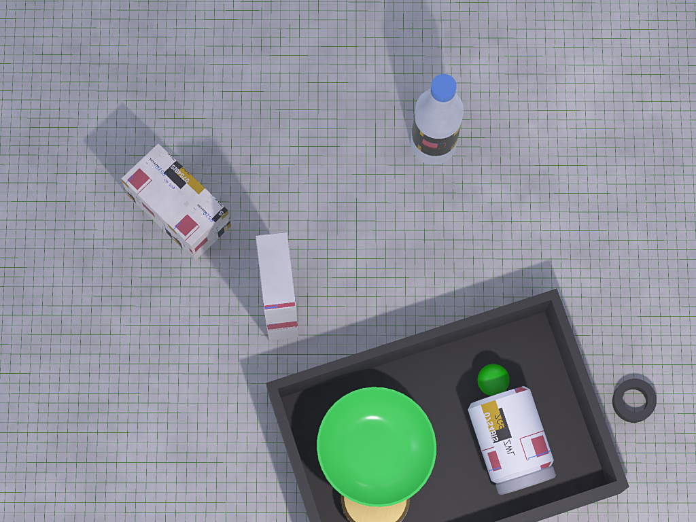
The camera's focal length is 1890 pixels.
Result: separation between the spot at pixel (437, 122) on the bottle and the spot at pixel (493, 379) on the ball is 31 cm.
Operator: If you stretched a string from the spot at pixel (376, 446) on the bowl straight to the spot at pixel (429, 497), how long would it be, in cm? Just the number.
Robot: 9
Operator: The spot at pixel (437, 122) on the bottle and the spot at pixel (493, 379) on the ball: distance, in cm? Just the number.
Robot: 31
